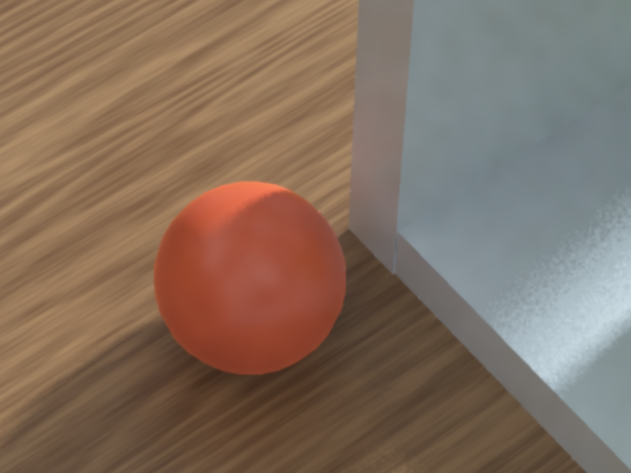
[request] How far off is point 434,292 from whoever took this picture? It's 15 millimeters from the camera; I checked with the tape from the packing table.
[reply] It looks closer to 469 millimeters, so I'd double-check that 15 millimeters.
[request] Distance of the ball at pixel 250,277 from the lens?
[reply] Estimated at 436 millimeters.
